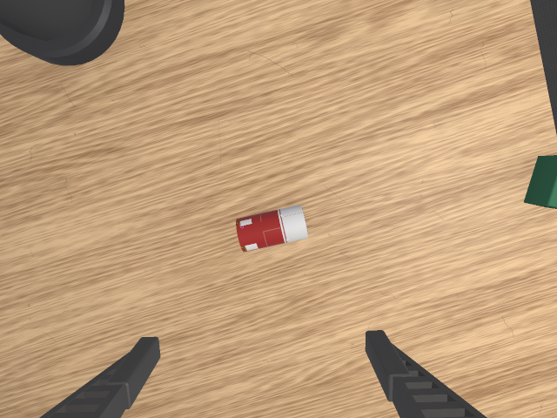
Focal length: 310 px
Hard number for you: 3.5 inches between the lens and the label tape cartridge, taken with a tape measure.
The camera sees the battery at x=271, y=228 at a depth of 8.7 inches.
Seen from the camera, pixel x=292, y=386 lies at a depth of 10.4 inches.
